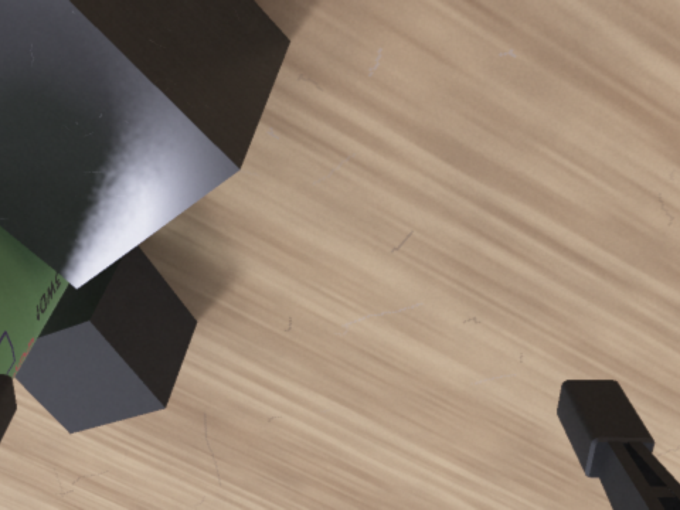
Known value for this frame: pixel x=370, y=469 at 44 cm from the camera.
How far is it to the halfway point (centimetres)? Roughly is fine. 22 cm.
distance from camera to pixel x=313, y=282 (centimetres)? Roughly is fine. About 36 cm.
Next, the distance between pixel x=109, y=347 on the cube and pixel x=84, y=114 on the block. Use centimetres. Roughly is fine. About 13 cm.
